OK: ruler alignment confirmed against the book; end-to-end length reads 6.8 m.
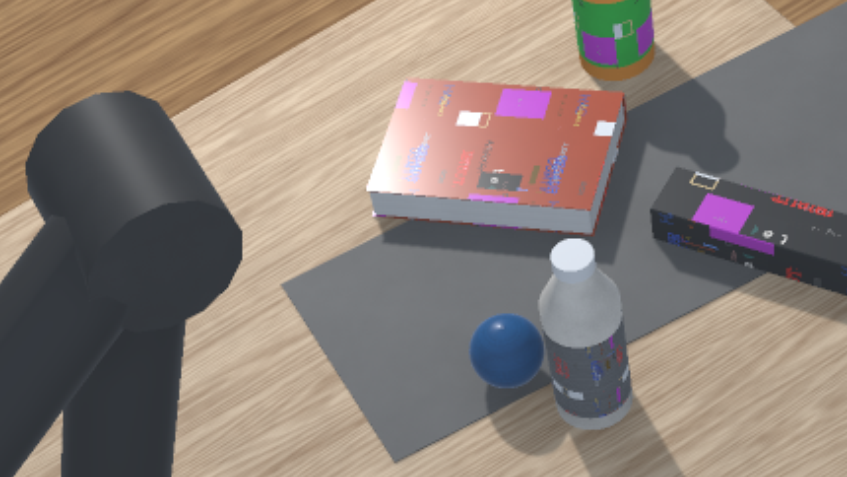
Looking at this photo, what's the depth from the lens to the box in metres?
about 1.63 m

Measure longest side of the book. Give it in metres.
6.8 m can't be right. It looks like about 0.19 m.

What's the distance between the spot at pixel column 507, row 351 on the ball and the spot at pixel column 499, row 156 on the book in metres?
about 0.22 m

